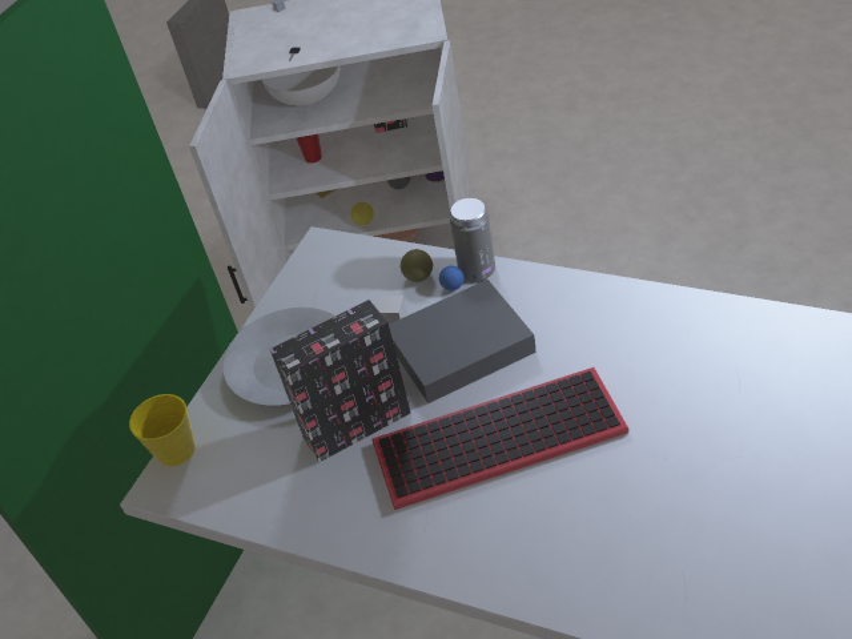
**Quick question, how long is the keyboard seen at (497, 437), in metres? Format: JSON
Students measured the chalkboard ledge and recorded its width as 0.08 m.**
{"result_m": 0.4}

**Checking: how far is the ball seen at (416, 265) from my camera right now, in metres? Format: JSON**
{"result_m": 1.8}

